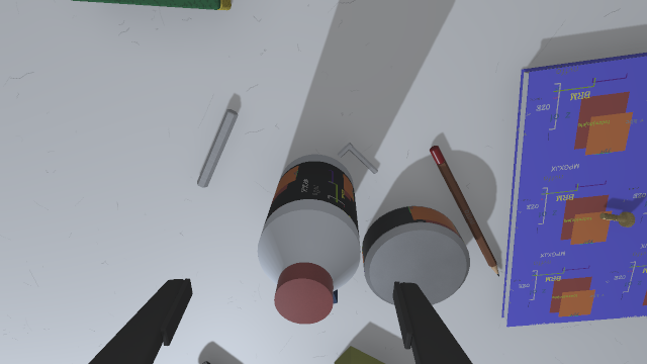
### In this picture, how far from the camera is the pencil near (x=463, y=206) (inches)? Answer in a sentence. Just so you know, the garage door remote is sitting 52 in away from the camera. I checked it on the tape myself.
Its depth is about 11.8 in.

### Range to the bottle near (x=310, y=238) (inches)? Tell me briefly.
7.9 in or so.

